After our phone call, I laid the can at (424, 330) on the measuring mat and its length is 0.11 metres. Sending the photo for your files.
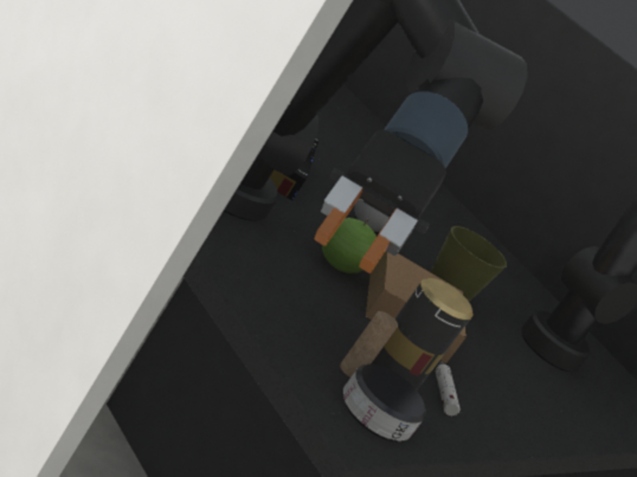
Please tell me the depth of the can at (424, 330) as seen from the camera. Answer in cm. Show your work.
Real size = 11.0 cm (from the question)
Opposite edges: (395, 371), (454, 288)
Size in the image = √((454 - 395)² + (371 - 288)²) = 102 px
Focal length ≈ 1150 px
Depth = focal length × real size / size in the image = 1150 × 11.0 / 102 = 124.0 cm
